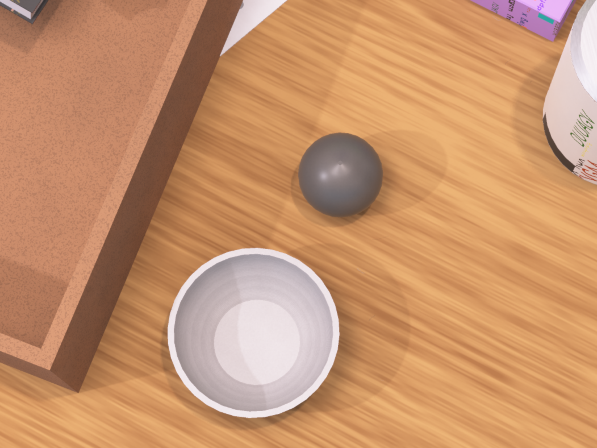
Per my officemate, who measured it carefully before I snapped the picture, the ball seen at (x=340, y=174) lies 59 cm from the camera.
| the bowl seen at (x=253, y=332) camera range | 60.7 cm |
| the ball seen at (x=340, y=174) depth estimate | 59 cm |
